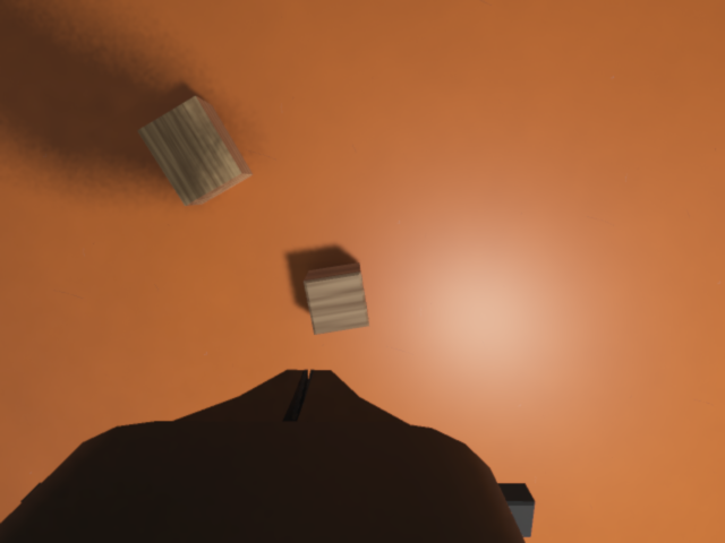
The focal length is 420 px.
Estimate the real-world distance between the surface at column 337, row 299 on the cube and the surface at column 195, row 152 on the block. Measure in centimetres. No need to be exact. roughly 11 centimetres
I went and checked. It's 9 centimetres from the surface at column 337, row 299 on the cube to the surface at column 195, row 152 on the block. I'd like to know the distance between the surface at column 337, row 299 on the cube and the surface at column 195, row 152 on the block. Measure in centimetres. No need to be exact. 9 centimetres
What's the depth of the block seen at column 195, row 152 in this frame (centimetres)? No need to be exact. roughly 19 centimetres
